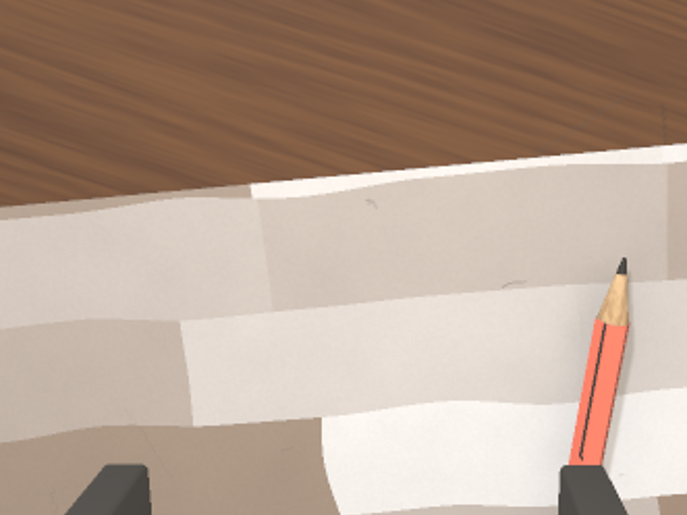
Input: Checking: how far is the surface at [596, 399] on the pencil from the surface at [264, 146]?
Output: 8.3 centimetres
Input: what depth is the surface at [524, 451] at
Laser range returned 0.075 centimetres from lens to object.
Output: I think there's been a mix-up: it looks like 13.3 centimetres, not 0.075 centimetres.
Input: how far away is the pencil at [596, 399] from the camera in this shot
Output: About 12 centimetres.
